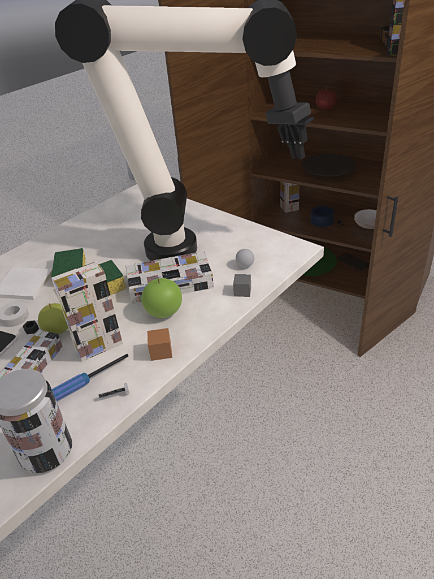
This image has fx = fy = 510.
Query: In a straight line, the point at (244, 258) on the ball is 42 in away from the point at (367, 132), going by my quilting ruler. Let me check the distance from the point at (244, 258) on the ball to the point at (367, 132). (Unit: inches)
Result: 42
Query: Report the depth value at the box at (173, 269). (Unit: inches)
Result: 47.3
